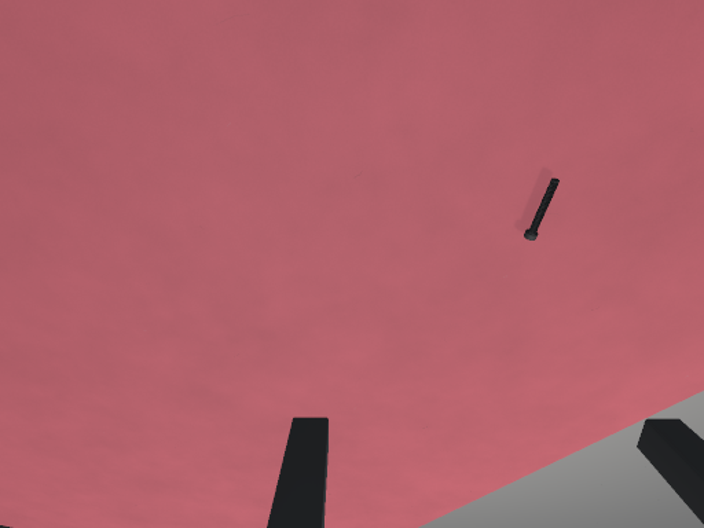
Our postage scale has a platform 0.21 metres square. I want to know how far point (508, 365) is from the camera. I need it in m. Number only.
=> 0.278
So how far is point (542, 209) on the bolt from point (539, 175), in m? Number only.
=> 0.017
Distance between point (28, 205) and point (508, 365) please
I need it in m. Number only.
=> 0.299
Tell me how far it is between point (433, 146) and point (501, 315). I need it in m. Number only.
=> 0.119
